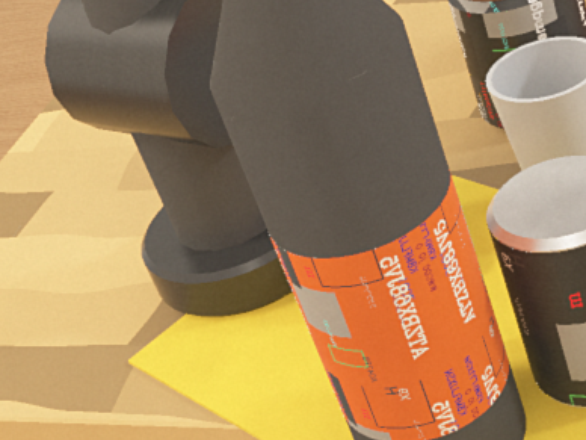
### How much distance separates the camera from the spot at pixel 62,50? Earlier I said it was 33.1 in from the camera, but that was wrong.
32.6 in.

